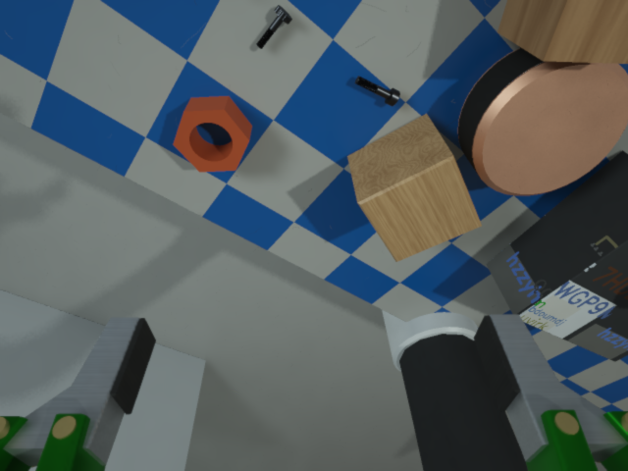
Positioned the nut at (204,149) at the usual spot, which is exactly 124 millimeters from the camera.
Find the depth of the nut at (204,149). 124 millimeters from the camera.
